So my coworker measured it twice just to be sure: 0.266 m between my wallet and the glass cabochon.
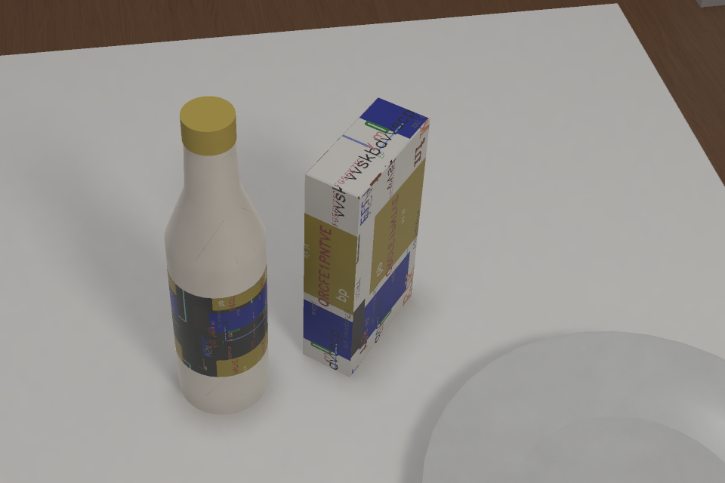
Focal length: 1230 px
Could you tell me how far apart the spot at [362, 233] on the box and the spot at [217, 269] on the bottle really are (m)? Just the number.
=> 0.091
